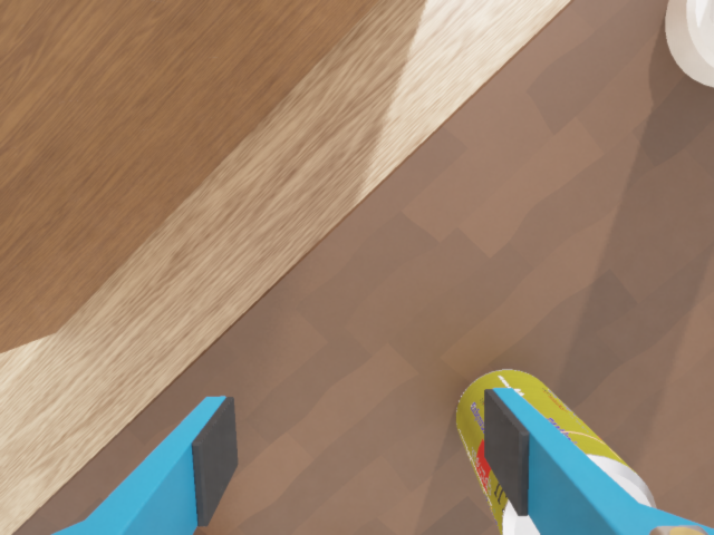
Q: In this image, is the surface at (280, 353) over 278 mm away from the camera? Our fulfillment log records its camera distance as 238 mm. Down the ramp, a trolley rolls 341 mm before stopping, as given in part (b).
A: Nope.
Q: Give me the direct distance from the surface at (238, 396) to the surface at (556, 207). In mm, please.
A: The vector from the surface at (238, 396) to the surface at (556, 207) has a length of 222 mm.
